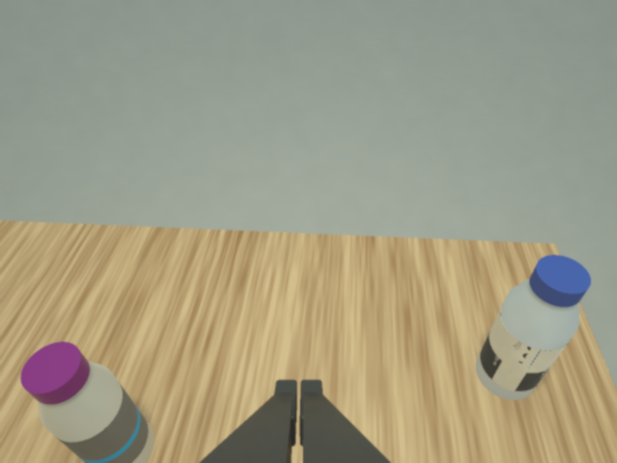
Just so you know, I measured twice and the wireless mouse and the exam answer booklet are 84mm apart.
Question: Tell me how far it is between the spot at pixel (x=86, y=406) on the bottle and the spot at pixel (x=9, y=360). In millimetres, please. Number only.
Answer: 181

